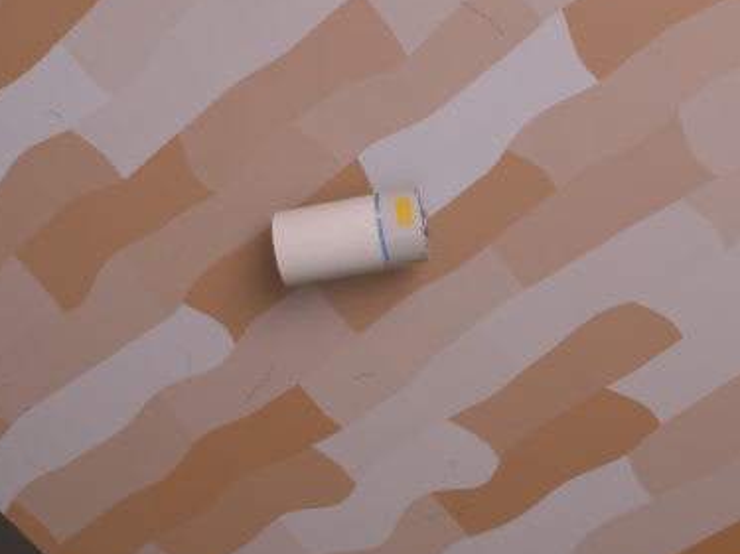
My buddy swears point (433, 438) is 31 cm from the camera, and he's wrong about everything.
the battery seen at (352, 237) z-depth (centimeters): 31
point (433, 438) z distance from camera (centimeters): 37
